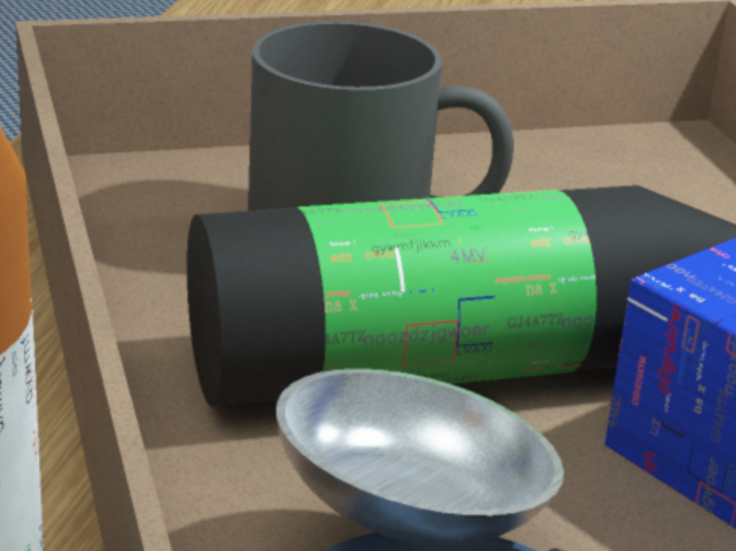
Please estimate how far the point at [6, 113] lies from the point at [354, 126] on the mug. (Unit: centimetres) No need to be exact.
Approximately 247 cm.

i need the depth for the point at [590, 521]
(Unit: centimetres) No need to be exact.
Approximately 59 cm.

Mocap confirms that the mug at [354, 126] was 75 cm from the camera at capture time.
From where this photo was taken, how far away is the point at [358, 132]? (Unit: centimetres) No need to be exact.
Approximately 75 cm.

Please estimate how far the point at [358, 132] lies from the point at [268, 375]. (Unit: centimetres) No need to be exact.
Approximately 15 cm.

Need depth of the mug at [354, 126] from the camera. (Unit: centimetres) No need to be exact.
75 cm.

